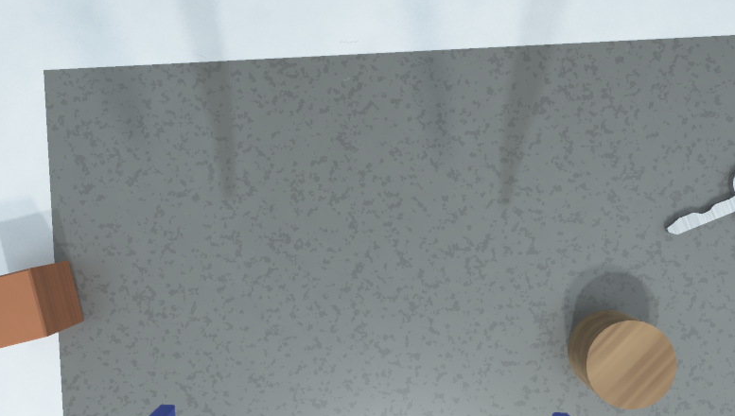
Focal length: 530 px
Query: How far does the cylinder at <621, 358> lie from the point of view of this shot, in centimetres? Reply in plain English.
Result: 21.2 cm, roughly.
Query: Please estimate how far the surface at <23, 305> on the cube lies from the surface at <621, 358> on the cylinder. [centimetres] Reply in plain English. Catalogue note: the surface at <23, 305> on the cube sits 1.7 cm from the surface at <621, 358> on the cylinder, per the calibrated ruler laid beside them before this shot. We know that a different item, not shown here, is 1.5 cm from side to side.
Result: Roughly 23.8 cm. The 1.7 cm figure must have the wrong number or unit.
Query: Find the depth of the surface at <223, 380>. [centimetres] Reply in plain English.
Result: Roughly 23.4 cm from the viewpoint.
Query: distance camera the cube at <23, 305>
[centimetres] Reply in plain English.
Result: 20.6 cm.
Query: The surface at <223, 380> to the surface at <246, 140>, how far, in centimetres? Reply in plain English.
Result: Around 10.7 cm.
